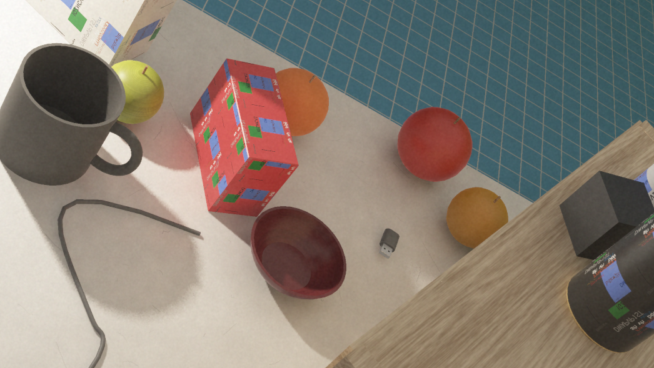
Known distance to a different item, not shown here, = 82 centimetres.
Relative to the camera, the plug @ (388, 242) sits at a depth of 105.8 centimetres.
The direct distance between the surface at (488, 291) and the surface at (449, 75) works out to 179.4 centimetres.
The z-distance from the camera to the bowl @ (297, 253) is 99.3 centimetres.
